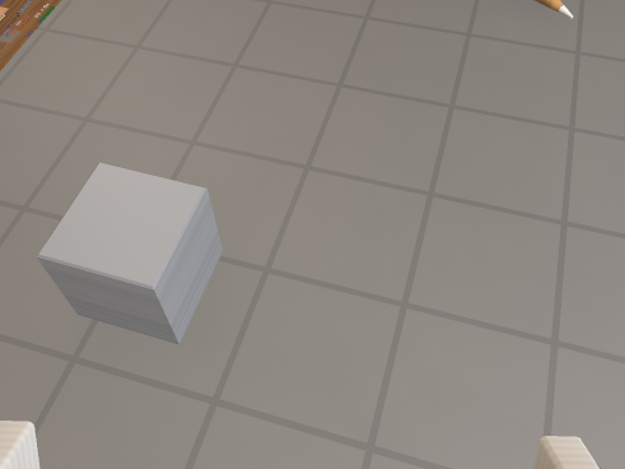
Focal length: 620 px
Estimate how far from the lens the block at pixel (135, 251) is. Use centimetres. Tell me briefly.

Approximately 16.7 centimeters.

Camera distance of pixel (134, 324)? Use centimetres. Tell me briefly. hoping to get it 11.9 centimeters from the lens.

I'd estimate 18.6 centimeters.

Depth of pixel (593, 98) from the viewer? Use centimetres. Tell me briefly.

About 24.7 centimeters.

